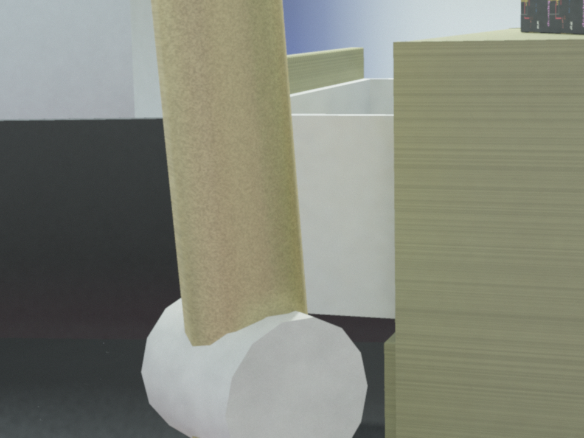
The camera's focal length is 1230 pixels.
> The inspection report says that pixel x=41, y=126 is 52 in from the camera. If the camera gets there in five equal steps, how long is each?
Going by the figure you gave, it's 10.4 in.
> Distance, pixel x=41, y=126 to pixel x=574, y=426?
I get 33.4 in.
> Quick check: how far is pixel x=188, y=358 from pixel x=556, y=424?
7.5 in
